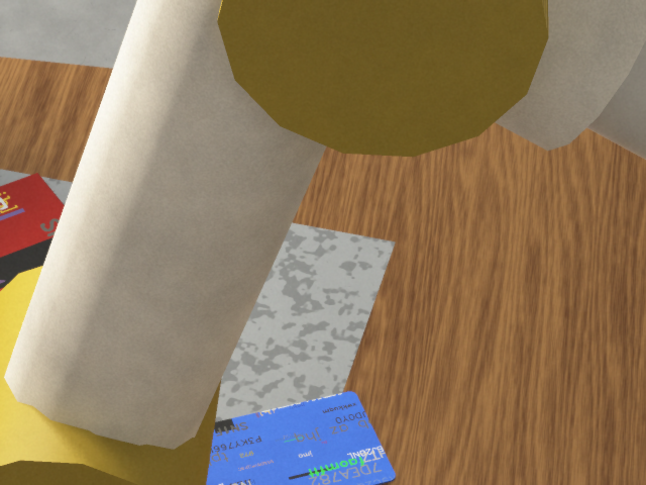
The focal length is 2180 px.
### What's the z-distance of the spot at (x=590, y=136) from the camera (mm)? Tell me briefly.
1080mm or so.

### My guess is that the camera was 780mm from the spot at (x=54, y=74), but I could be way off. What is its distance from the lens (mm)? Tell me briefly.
I'd estimate 1109mm.

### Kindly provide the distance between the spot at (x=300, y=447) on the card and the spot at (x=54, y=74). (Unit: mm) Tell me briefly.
Somewhere around 286mm.

